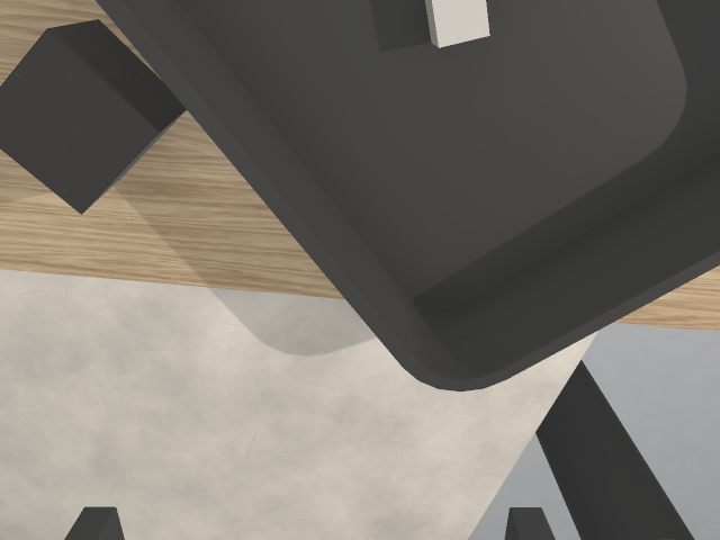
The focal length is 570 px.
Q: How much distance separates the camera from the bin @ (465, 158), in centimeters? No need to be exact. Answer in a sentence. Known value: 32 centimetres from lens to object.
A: The bin @ (465, 158) has a depth from the camera of 32 centimetres.
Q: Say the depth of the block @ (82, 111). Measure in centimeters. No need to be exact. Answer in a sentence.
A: The range from the camera to the block @ (82, 111) is 25 centimetres.
